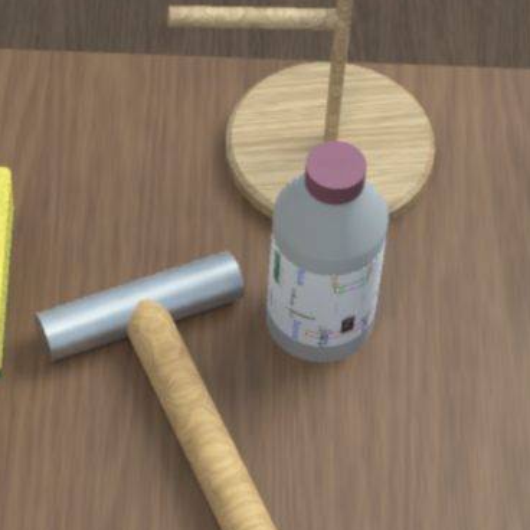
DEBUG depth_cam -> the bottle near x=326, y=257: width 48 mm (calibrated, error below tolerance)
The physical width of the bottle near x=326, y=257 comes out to 48 mm.
